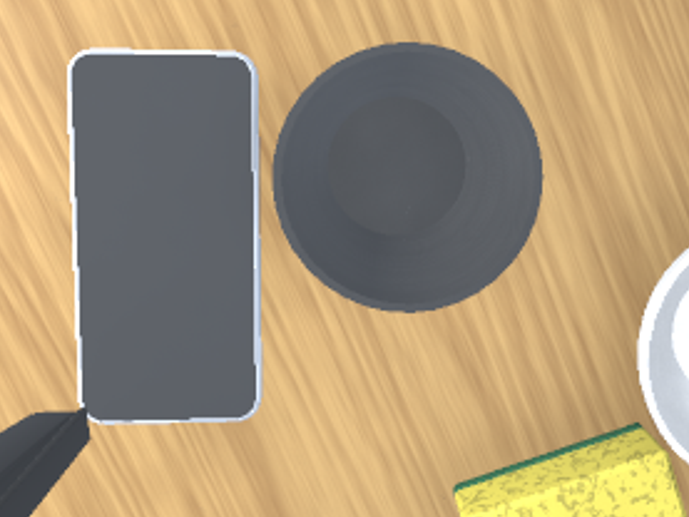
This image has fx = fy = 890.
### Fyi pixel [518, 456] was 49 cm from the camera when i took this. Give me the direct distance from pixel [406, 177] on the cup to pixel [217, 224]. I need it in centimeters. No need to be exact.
Around 10 cm

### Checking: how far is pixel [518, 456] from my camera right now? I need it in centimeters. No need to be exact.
49 cm

